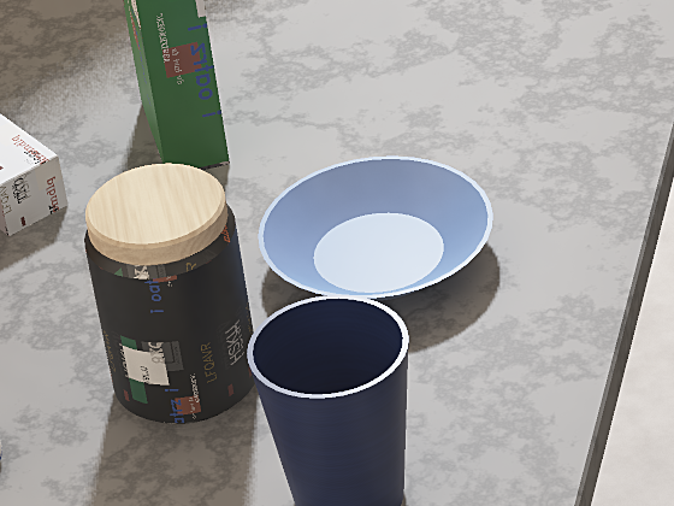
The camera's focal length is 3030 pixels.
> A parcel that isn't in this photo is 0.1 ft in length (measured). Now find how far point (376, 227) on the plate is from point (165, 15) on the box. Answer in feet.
0.6 ft
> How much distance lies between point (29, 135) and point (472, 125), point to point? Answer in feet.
0.9 ft
